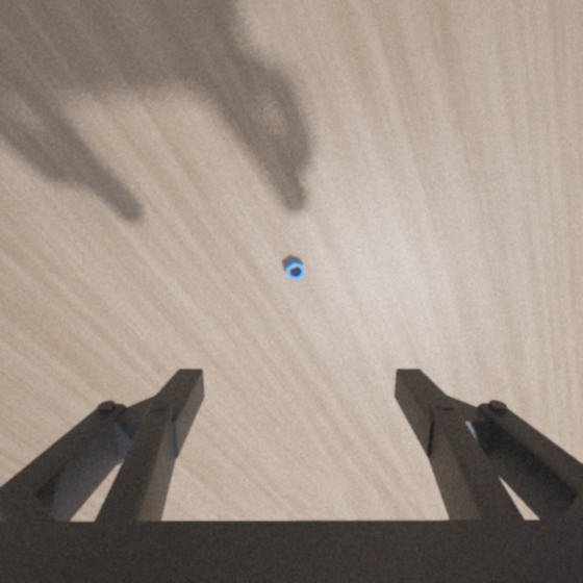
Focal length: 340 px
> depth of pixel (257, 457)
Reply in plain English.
Roughly 27.7 centimeters from the viewpoint.
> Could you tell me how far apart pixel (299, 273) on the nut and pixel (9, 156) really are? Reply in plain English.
Around 14.3 centimeters.
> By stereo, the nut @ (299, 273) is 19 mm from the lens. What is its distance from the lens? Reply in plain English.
19 mm can't be right. It looks like about 19 centimeters.
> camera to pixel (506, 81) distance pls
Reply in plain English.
Looks like 15.1 centimeters.
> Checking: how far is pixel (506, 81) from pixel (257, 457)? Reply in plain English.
~28.7 centimeters
